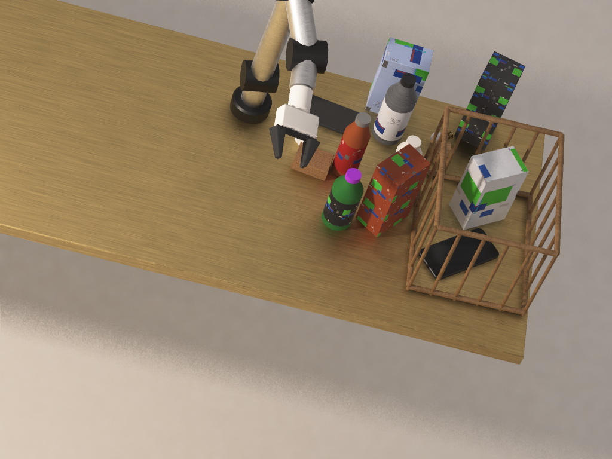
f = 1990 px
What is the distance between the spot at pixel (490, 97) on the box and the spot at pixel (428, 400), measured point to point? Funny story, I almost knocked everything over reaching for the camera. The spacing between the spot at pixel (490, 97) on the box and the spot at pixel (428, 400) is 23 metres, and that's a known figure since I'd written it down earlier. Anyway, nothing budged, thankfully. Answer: Roughly 0.99 metres. The 23 metres figure must have the wrong number or unit.
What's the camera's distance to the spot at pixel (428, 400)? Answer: 4.77 metres
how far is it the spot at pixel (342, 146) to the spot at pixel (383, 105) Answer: 0.14 metres
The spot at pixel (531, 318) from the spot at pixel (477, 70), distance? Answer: 0.8 metres
